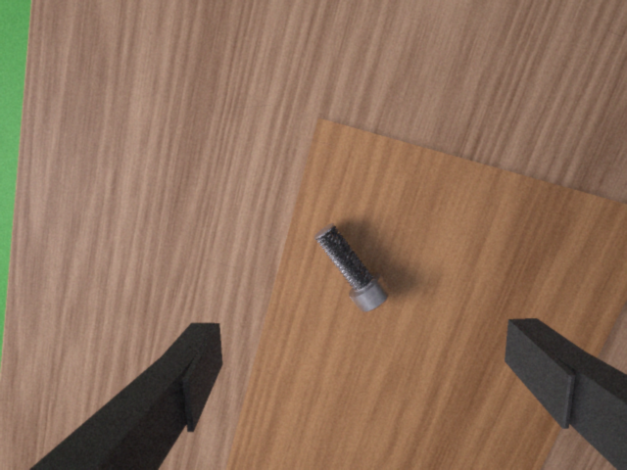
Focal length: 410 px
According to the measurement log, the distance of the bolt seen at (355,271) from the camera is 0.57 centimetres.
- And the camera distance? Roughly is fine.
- I think there's been a mix-up: it looks like 26 centimetres, not 0.57 centimetres.
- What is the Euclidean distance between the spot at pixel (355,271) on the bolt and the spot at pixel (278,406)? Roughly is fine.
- 13 centimetres.
